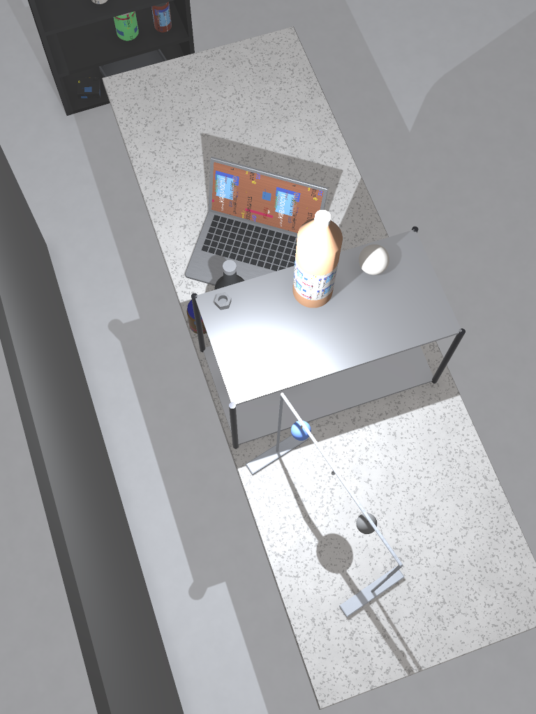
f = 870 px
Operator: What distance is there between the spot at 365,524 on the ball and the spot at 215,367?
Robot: 0.68m
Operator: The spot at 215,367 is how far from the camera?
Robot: 2.16m
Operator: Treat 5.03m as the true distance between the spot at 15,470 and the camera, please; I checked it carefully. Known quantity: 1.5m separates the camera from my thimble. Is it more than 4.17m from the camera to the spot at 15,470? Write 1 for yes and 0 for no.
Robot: 1
